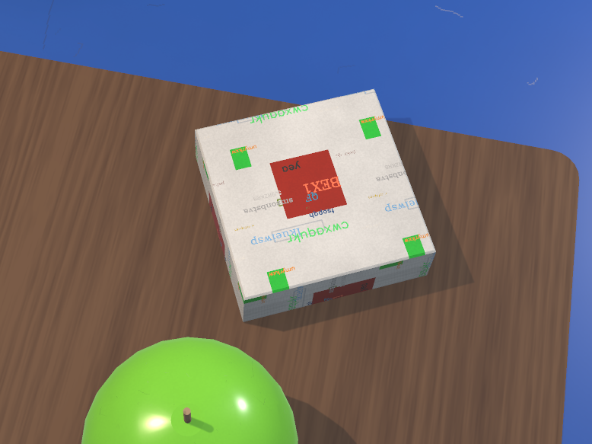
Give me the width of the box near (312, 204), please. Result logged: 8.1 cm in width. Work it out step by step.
True span ≈ 8.1 cm (your figure)
Answer: 8.1 cm
